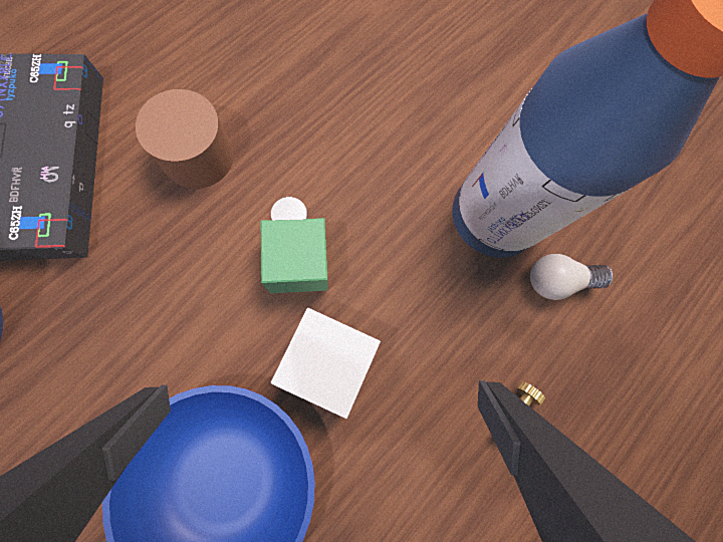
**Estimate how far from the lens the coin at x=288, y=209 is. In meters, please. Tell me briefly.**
0.245 m or so.

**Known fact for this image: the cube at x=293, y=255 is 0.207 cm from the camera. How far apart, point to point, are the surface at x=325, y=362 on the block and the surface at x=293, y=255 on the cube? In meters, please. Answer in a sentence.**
My estimate is 0.056 m.

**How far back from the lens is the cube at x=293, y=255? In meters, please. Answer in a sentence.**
Roughly 0.207 m. The 0.207 cm figure must have the wrong number or unit.

